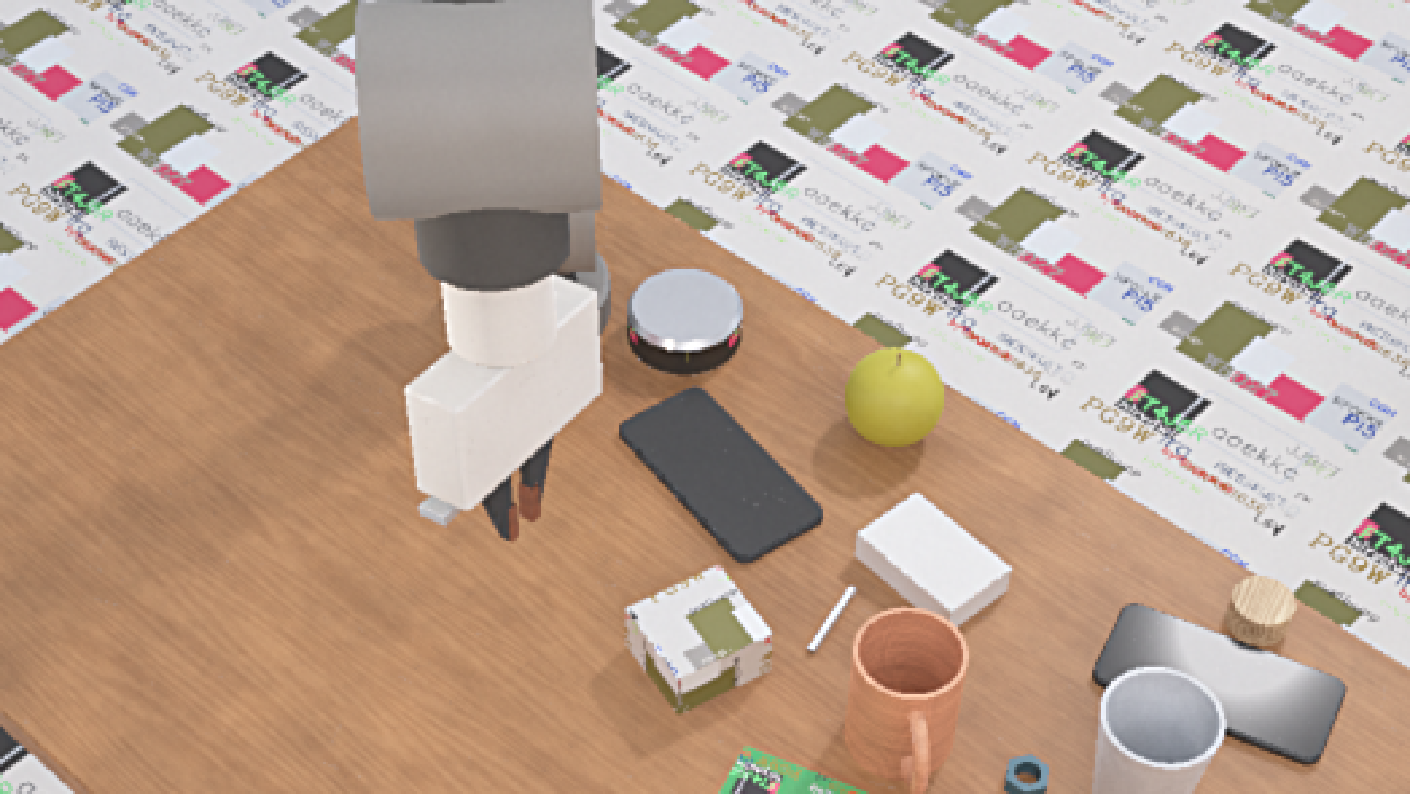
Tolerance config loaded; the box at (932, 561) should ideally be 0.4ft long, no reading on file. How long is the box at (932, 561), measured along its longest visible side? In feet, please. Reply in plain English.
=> I'd say 0.3ft.
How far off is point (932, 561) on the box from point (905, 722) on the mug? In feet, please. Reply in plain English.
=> Close to 0.5ft.
